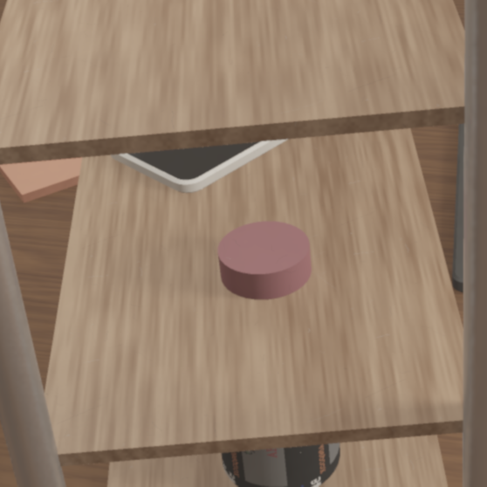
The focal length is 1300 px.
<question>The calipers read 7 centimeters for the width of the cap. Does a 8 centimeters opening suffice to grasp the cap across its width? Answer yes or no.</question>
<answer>Yes</answer>
